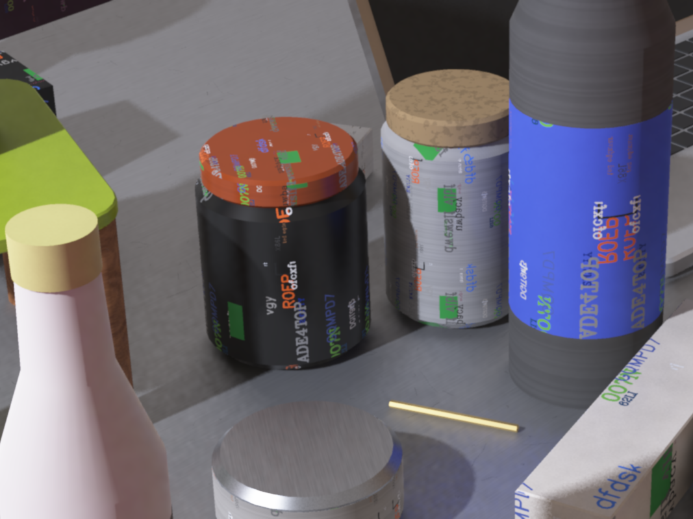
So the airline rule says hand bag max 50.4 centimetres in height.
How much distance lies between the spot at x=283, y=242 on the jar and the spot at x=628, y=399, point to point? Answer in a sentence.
The 3D distance between the spot at x=283, y=242 on the jar and the spot at x=628, y=399 comes to 18.7 centimetres.
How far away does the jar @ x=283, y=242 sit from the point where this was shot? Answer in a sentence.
In camera coordinates, the jar @ x=283, y=242 has a depth of 96.3 centimetres.
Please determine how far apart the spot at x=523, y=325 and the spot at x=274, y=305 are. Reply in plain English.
Straight-line distance, the spot at x=523, y=325 to the spot at x=274, y=305: 12.4 centimetres.
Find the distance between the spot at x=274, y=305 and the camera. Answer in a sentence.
The spot at x=274, y=305 has a depth from the camera of 98 centimetres.
